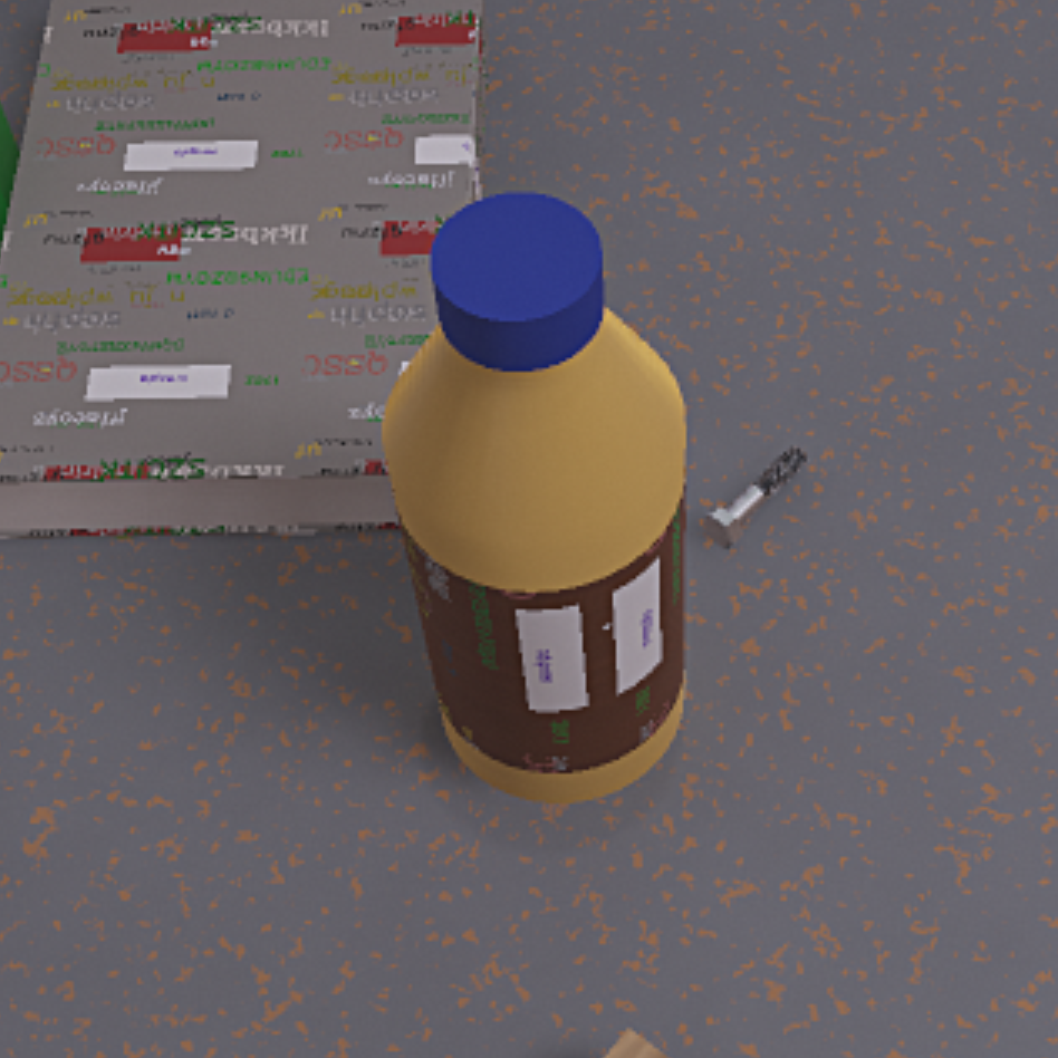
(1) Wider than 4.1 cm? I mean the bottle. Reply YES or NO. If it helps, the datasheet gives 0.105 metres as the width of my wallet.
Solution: YES
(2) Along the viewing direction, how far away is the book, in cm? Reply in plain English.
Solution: The z-distance from the camera to the book is 49.6 cm.
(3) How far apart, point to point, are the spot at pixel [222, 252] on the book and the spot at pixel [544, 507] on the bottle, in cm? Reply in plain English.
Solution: The spot at pixel [222, 252] on the book and the spot at pixel [544, 507] on the bottle are 19.5 cm apart.
